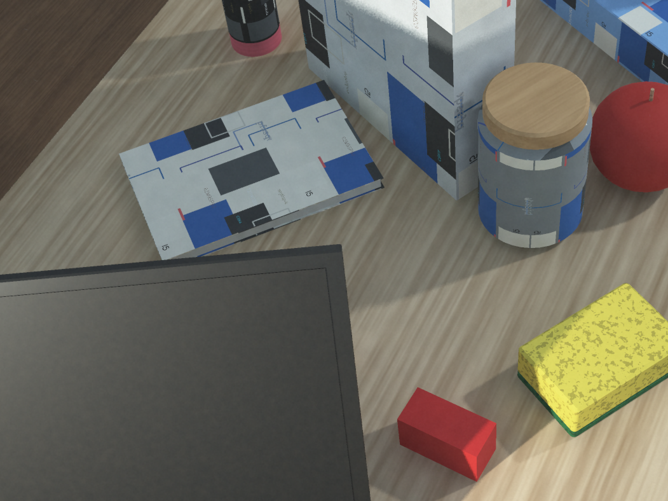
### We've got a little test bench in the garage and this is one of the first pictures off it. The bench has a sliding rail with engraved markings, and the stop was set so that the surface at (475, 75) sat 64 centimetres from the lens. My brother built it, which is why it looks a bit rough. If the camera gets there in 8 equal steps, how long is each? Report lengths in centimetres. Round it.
8 centimetres

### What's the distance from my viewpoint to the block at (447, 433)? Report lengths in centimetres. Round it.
about 58 centimetres

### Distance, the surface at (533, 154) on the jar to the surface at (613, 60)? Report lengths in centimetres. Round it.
about 19 centimetres

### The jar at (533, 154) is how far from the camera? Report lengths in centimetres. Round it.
about 62 centimetres

